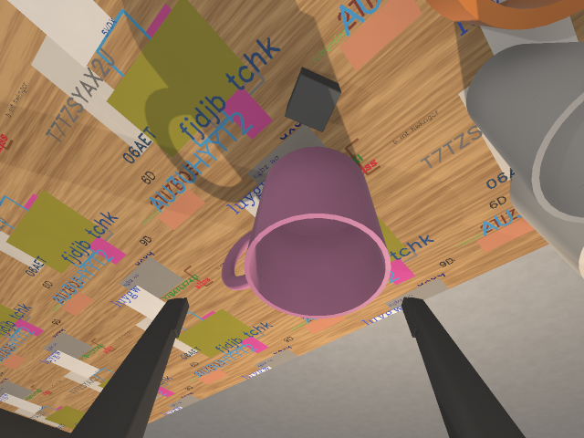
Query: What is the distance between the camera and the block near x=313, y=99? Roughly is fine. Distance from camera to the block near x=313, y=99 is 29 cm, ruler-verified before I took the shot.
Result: 29 cm
